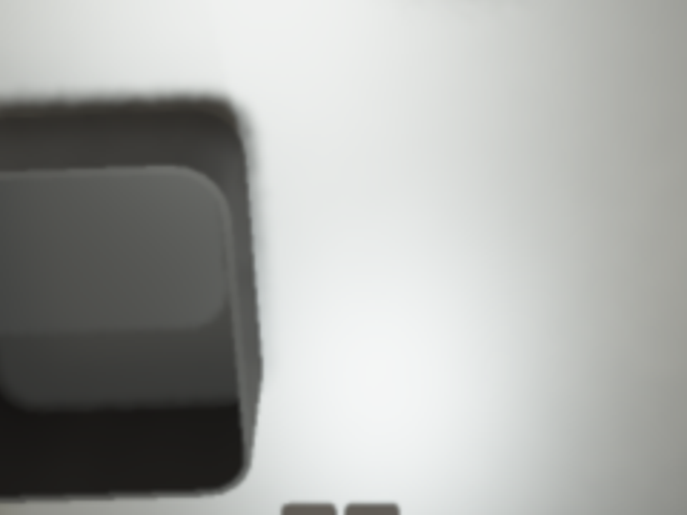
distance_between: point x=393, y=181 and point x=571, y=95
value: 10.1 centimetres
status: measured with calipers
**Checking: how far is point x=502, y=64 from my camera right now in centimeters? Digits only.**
50

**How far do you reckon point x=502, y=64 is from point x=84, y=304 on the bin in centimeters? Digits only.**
26.1

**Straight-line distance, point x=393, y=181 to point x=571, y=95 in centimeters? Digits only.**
10.1

